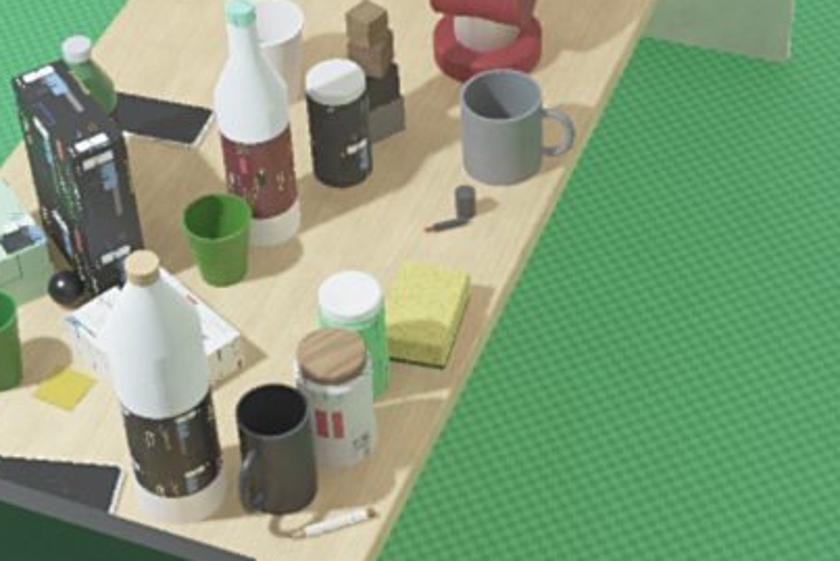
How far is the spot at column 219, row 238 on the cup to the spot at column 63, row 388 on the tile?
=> A straight line from the spot at column 219, row 238 on the cup to the spot at column 63, row 388 on the tile would be 0.23 m long.
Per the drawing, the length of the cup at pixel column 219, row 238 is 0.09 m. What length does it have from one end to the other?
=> Along its longest axis, the cup at pixel column 219, row 238 measures 0.09 m.
